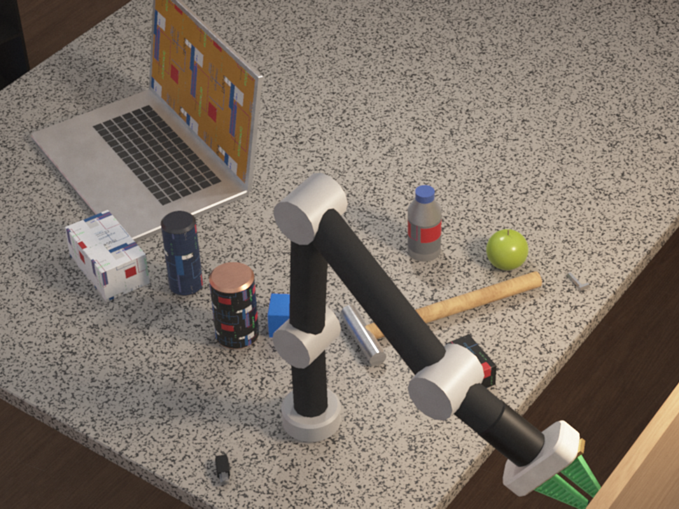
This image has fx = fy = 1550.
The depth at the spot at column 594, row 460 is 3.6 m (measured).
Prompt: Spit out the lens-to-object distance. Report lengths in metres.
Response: 3.6

